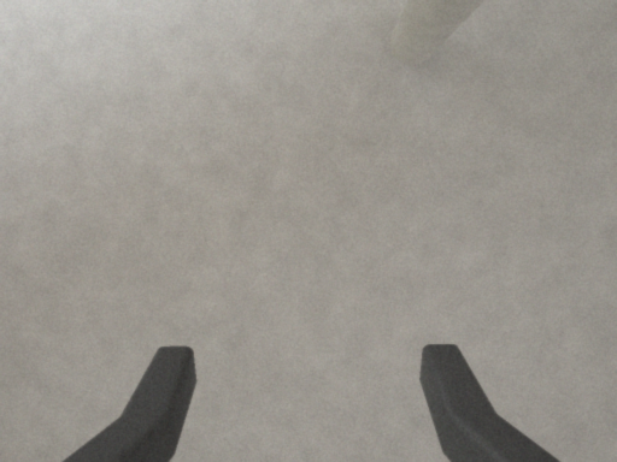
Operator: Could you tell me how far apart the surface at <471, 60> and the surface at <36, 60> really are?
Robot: About 890 millimeters apart.
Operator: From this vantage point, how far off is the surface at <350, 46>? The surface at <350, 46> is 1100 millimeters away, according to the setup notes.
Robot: The answer is 1100 millimeters.
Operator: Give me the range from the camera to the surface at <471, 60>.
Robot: The camera is 1093 millimeters from the surface at <471, 60>.
